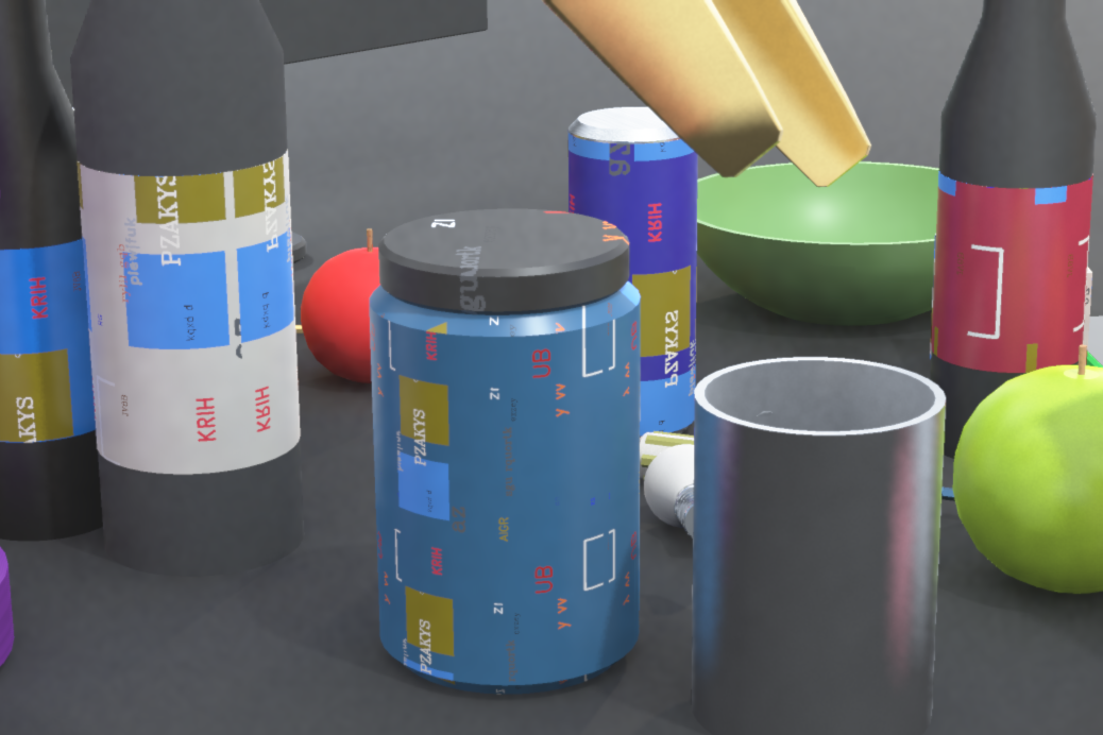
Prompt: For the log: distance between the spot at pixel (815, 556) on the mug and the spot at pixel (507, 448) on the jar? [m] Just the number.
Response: 0.102

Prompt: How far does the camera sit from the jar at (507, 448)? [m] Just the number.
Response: 0.749

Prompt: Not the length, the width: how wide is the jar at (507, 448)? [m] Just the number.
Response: 0.085

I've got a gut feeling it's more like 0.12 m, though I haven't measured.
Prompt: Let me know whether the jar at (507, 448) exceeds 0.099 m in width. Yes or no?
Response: No

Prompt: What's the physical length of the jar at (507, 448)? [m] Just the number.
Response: 0.159

